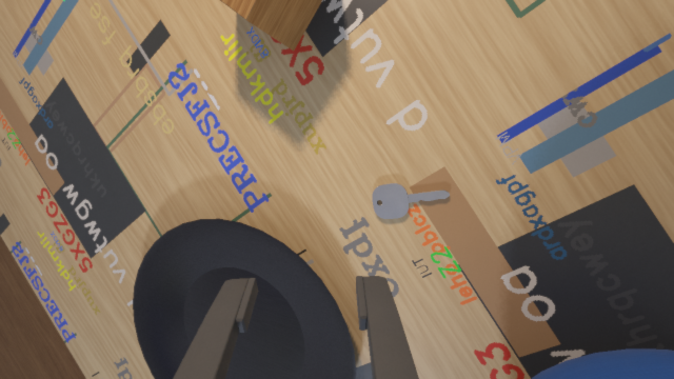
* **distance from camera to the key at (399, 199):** 0.2 m
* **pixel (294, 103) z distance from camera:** 0.21 m
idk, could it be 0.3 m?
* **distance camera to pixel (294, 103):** 0.21 m
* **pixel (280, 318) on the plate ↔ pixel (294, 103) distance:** 0.18 m
